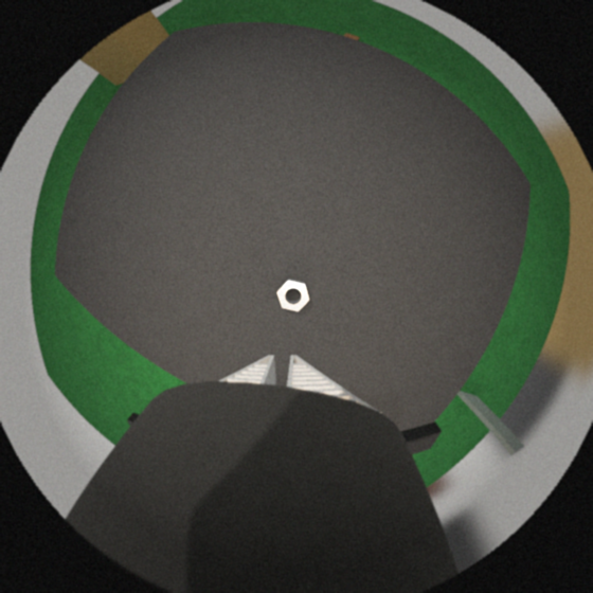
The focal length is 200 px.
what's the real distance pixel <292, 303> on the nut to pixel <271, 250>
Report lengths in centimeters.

It comes to 8.2 centimetres.

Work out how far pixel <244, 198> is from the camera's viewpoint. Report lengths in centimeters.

It's roughly 26.2 centimetres from the lens.

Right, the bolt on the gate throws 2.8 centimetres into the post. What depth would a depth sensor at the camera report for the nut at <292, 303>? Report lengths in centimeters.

About 28.4 centimetres.

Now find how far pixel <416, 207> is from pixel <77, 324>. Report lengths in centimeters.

Straight line: 304.9 centimetres.

